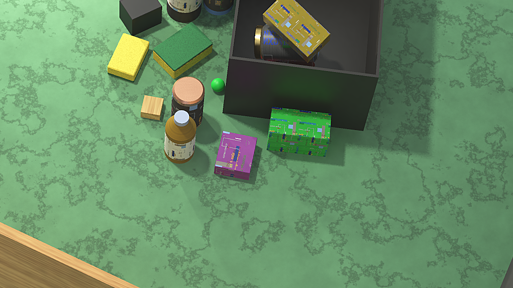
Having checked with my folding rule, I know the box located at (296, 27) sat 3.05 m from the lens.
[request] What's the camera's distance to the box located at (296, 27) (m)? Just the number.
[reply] 3.05
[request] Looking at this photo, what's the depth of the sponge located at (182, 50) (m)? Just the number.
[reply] 3.21
